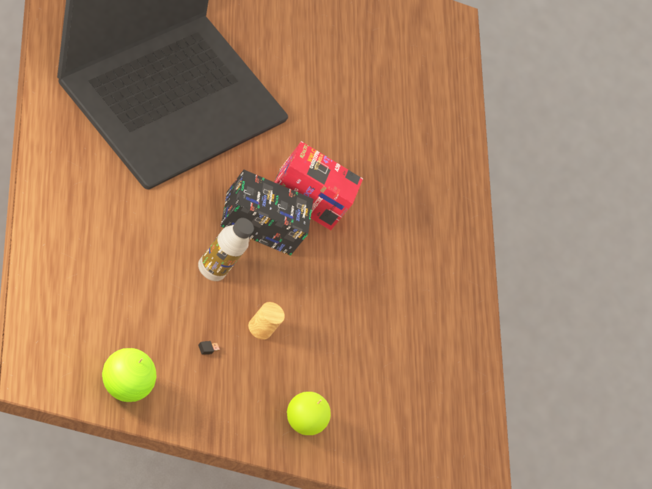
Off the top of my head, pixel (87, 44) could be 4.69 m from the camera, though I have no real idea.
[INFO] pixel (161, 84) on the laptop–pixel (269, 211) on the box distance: 0.3 m.
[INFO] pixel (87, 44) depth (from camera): 3.92 m.
